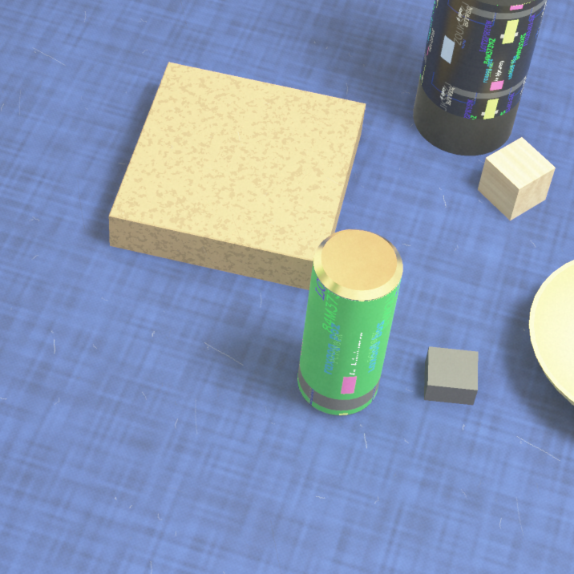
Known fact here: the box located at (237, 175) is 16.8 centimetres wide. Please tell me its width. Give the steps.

Real size ≈ 16.8 cm (given)
So the width is 16.8 cm.
